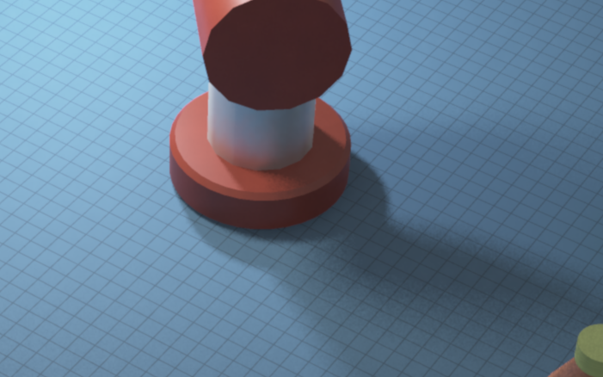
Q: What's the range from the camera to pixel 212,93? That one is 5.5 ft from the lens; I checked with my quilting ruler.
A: 5.5 ft
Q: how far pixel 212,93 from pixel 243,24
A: 0.4 ft
